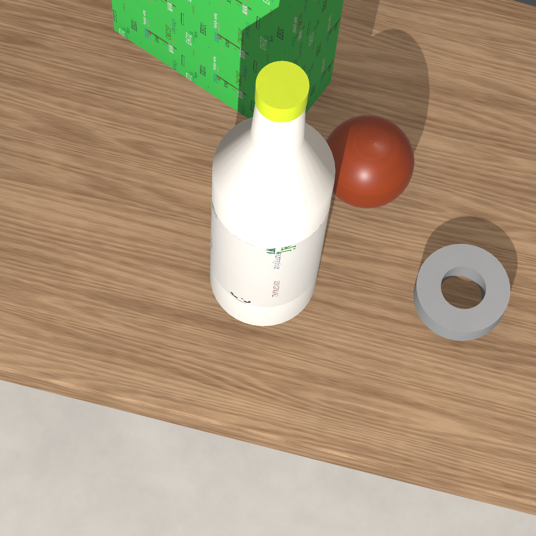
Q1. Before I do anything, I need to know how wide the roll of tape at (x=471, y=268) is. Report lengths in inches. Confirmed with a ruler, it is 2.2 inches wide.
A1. 2.2 inches

